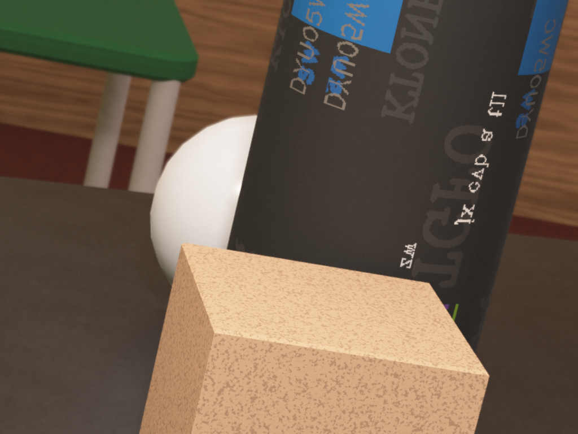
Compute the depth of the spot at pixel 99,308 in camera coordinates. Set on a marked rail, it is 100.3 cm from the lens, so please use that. 100.3 cm
